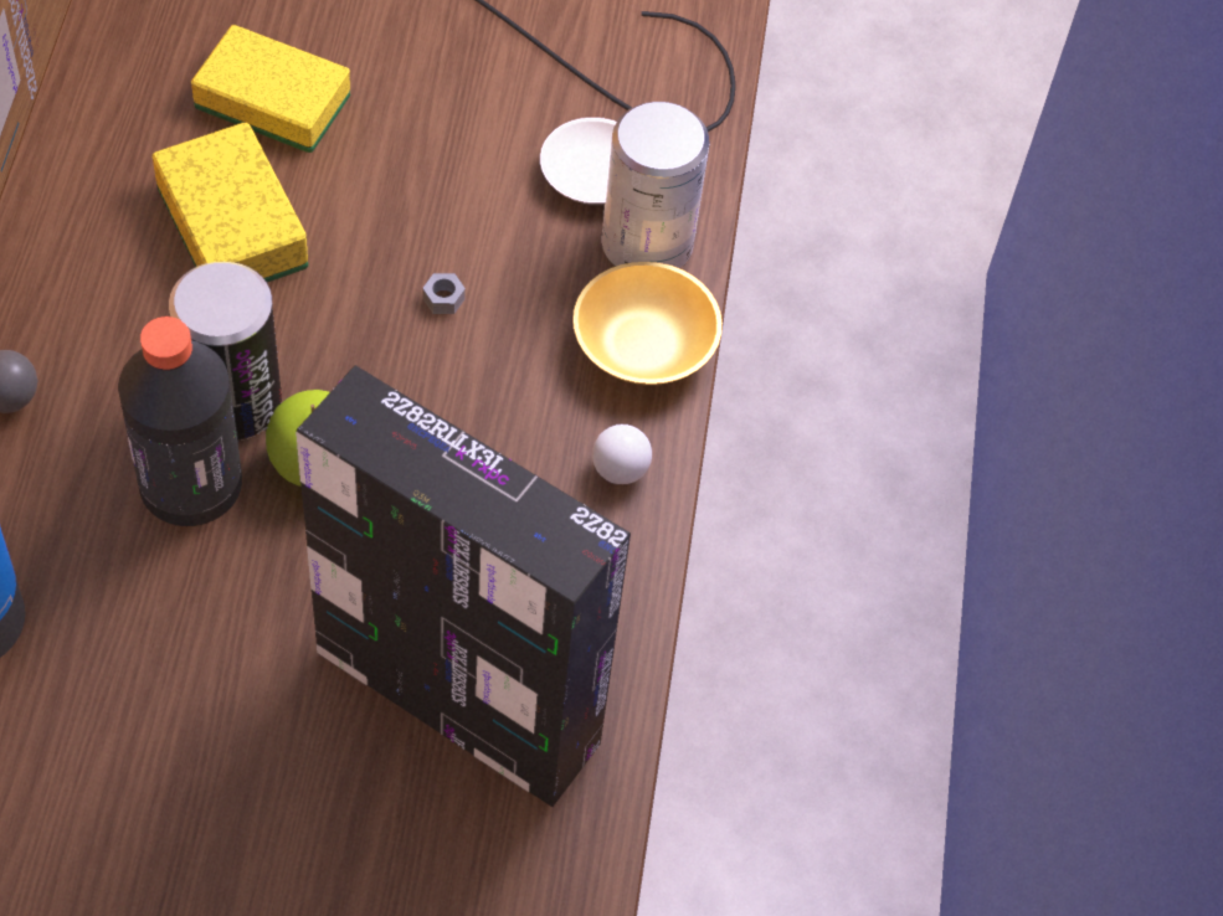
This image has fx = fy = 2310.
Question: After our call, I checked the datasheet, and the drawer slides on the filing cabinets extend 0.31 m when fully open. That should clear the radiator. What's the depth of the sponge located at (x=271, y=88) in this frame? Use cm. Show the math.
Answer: Actual size ≈ 10.5 cm
Edge pixels: (205, 62), (337, 114)
Size in the image = √((337 - 205)² + (114 - 62)²) = 142 px
Depth = focal length · actual size / size in the image = 2310 · 10.5 / 142 = 170.8 cm
